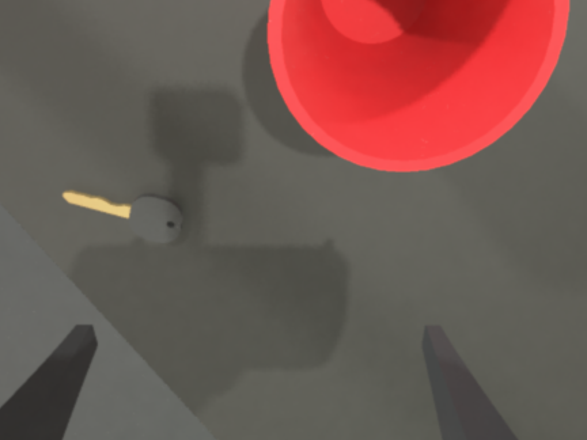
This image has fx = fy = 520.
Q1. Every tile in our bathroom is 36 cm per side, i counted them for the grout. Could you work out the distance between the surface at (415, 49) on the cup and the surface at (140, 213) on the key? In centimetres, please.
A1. 14.8 cm

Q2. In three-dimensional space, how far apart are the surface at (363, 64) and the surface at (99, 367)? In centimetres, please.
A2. 165 cm

